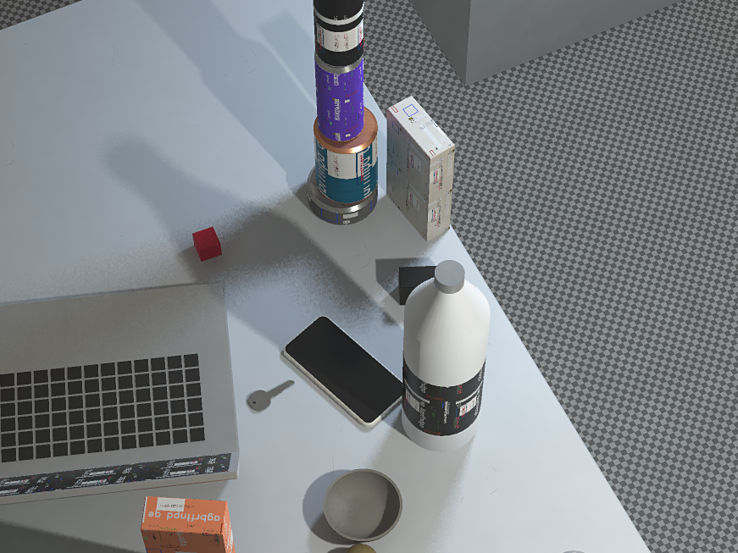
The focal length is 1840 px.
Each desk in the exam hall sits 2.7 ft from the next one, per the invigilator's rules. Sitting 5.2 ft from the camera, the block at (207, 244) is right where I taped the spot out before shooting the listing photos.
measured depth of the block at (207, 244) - 5.2 ft.
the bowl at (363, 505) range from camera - 4.8 ft.
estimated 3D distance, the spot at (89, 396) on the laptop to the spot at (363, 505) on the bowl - 0.8 ft.
